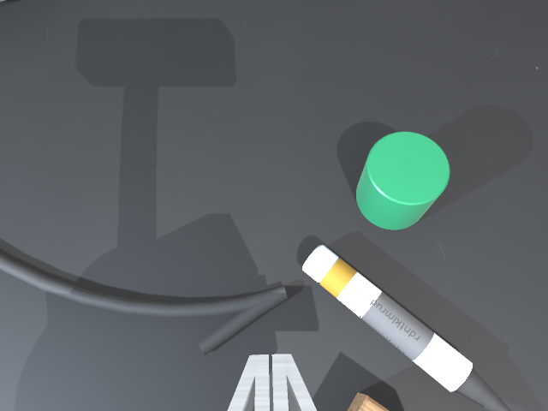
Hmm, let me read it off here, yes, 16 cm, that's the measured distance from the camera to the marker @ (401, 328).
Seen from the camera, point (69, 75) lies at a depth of 22.2 cm.
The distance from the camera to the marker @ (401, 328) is 16 cm.
